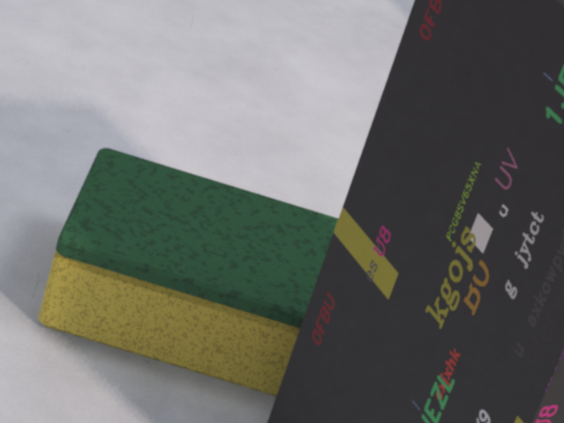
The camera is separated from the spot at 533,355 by 422 millimeters.
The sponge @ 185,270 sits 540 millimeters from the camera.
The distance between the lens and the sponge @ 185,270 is 540 millimeters.
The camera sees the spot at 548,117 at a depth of 416 millimeters.
